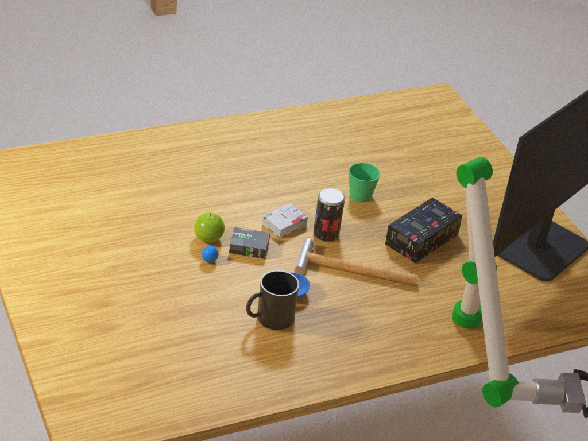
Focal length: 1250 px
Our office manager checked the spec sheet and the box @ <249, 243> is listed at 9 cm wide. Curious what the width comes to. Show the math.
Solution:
True span = 9.0 cm (from the question)
There's nothing to calculate: the width is 9.0 cm.
